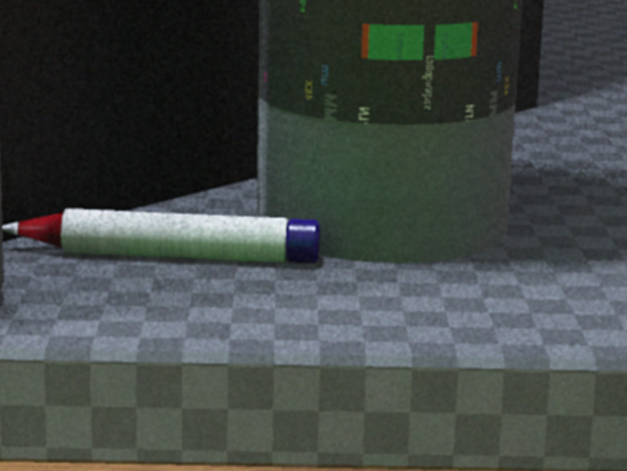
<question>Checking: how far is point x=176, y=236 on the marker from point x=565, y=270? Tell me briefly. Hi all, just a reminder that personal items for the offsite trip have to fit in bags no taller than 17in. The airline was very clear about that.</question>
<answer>Roughly 4.3in.</answer>
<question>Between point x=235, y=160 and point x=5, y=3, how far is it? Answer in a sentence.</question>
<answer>My estimate is 4.3in.</answer>
